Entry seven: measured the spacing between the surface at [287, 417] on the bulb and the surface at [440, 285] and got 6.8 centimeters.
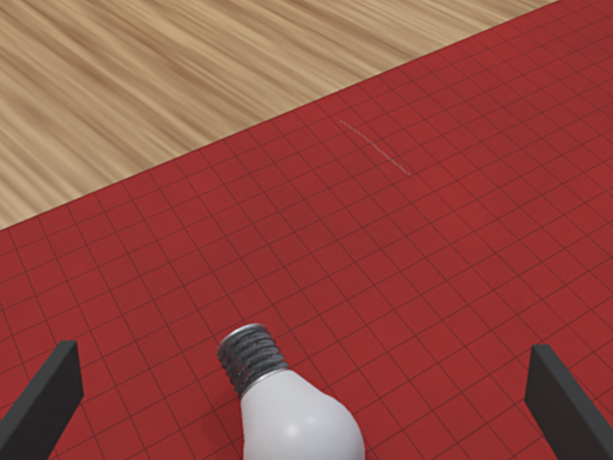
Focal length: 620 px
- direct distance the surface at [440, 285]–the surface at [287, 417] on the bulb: 6.8 centimeters
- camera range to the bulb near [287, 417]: 12.3 centimeters
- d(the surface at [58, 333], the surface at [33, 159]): 6.9 centimeters
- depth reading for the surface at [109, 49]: 23.6 centimeters
